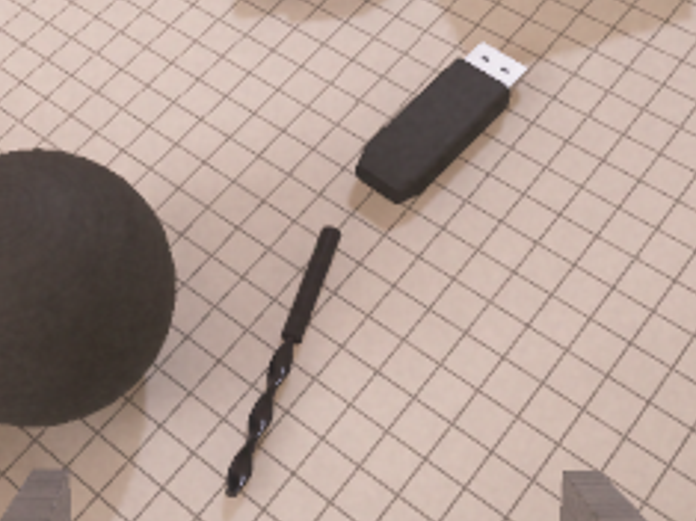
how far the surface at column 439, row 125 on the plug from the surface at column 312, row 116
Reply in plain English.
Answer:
Somewhere around 1.3 inches.
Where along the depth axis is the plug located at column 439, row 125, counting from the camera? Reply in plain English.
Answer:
9.9 inches from the camera.
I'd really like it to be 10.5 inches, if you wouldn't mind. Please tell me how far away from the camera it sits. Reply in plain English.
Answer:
That's 9.9 inches.
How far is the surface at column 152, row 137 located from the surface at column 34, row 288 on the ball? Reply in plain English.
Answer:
Somewhere around 3.5 inches.
